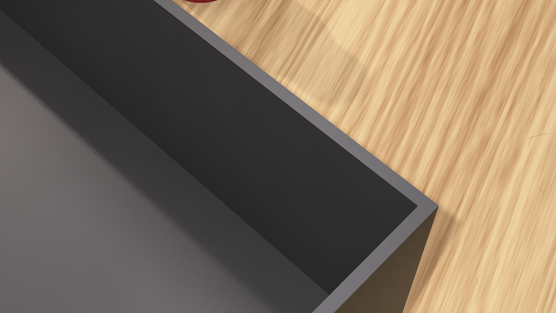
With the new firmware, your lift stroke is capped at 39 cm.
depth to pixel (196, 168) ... 40 cm
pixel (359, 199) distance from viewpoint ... 30 cm
